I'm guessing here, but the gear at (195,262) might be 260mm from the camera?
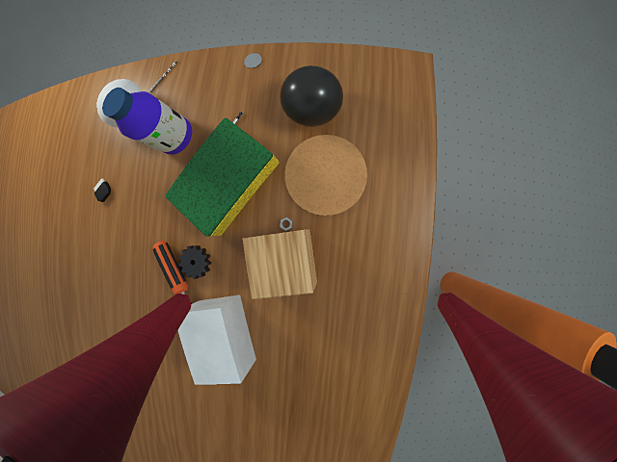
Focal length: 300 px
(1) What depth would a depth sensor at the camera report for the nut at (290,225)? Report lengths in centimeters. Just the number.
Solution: 32.2
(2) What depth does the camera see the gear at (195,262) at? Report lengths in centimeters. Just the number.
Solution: 32.8
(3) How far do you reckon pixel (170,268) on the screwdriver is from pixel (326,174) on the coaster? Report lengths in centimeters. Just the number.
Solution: 21
